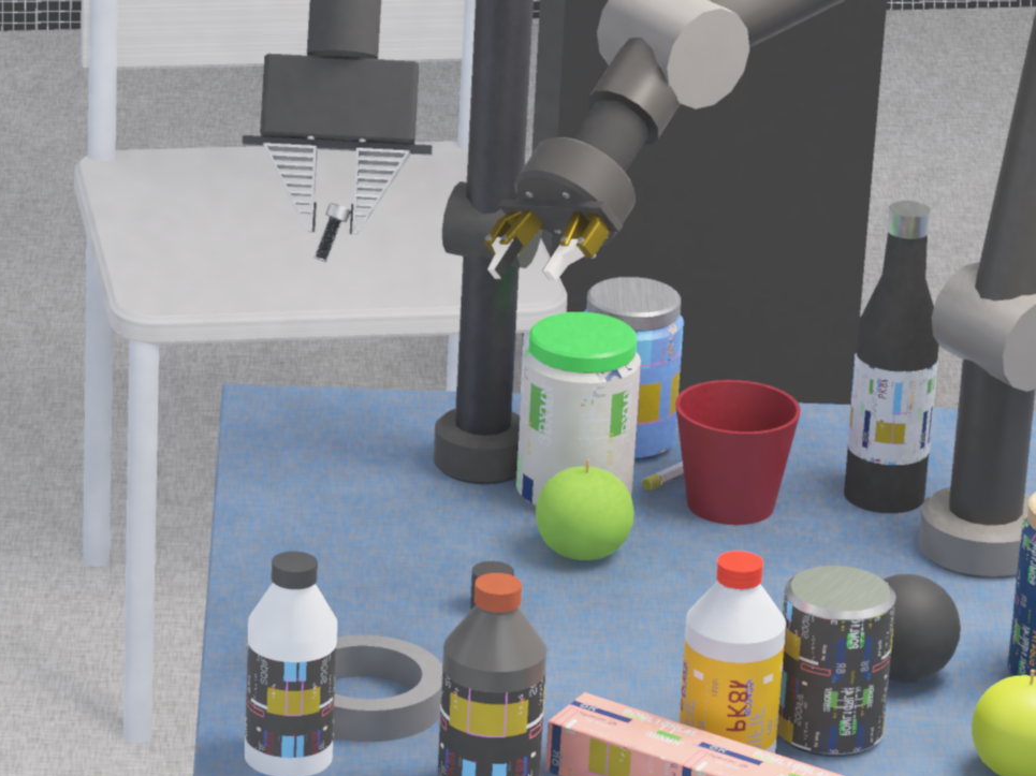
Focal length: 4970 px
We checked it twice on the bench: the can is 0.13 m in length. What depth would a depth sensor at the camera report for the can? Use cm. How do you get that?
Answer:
Real size = 13.0 cm, as given
Edges: (831, 756), (840, 565)
Size in the image = sqrt((840 - 831)^2 + (756 - 565)^2) = 191 px
Distance from the camera = focal length * real size / size in the image = 4970 * 13.0 / 191 = 338.3 cm
